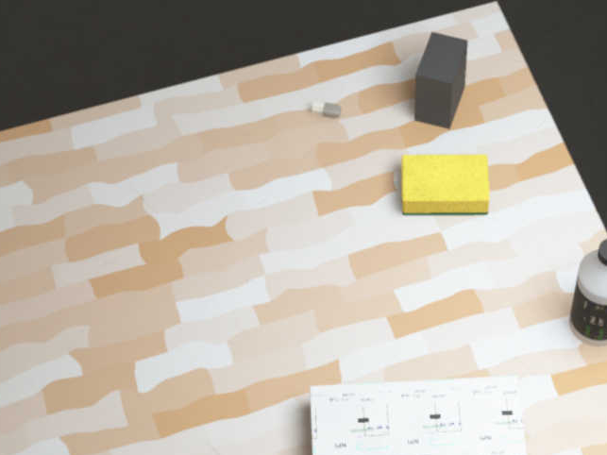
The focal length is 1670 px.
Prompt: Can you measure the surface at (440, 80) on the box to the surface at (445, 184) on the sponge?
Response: My estimate is 0.13 m.

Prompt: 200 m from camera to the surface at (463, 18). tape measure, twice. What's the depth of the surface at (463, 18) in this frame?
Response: 200 m can't be right. It looks like about 2.24 m.

